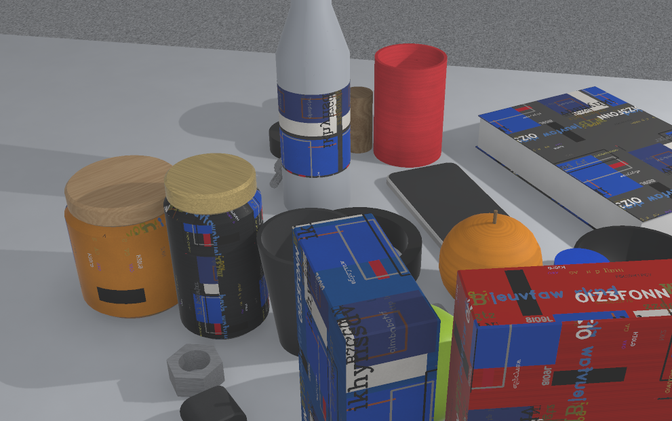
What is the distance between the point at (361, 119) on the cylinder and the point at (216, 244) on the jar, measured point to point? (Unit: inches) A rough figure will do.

12

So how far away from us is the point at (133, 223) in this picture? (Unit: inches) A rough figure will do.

22

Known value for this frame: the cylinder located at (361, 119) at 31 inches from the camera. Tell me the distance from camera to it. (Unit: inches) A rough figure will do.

31

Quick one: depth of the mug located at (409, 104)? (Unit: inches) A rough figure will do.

29

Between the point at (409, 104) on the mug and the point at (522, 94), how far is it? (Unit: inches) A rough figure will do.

9

